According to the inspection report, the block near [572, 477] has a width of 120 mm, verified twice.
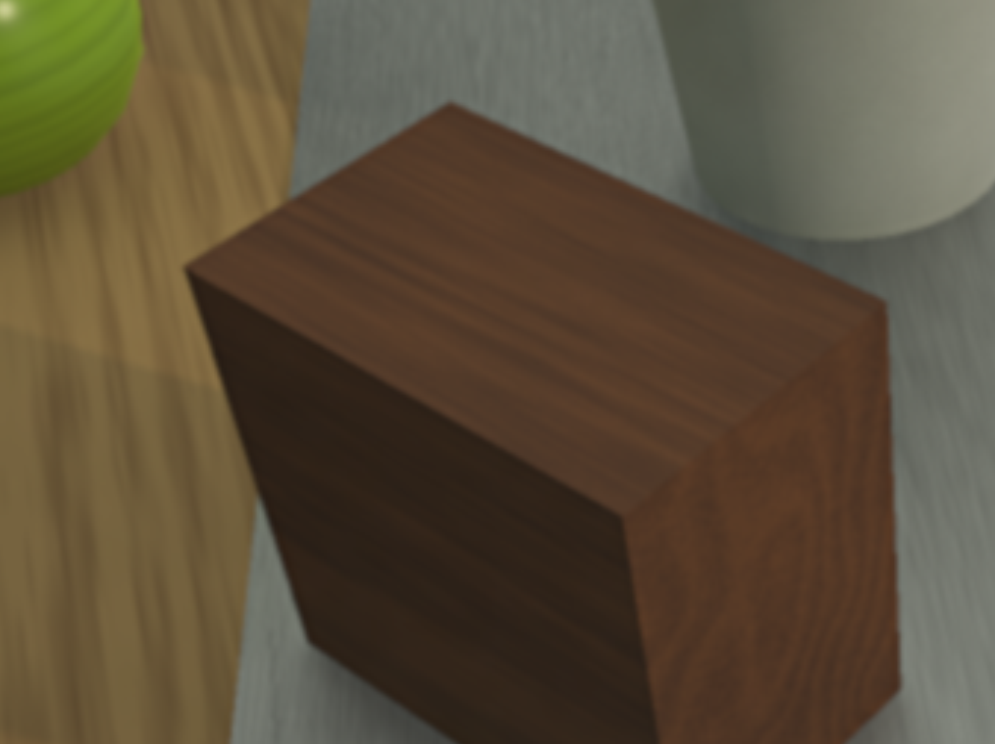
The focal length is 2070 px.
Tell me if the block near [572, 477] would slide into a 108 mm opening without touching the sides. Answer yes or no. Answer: No.
